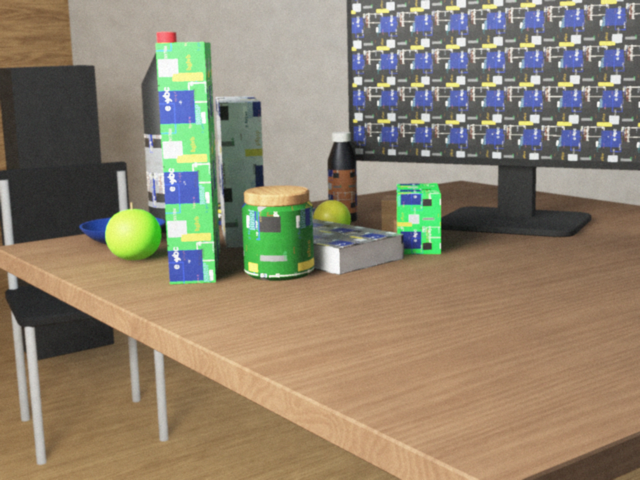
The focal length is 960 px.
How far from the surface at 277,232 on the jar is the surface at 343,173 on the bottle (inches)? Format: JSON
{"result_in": 15.7}
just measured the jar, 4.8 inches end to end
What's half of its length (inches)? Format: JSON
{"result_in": 2.4}
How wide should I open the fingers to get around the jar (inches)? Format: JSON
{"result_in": 3.4}
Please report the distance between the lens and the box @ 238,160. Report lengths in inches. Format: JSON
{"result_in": 54.2}
